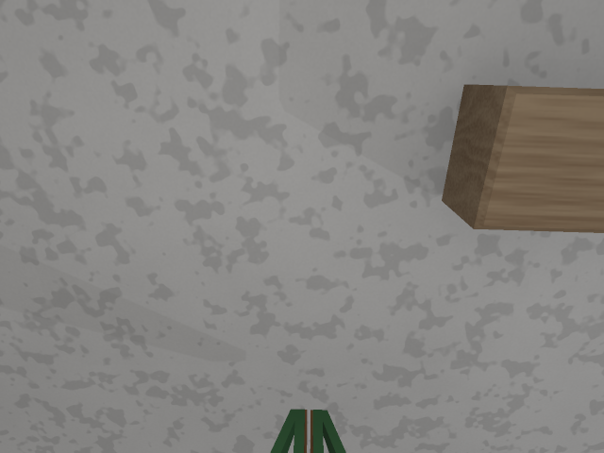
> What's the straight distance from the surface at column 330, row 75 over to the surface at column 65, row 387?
Approximately 13.6 centimetres.
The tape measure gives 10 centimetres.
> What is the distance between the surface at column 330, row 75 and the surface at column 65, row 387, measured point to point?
I'll go with the given 10 centimetres.
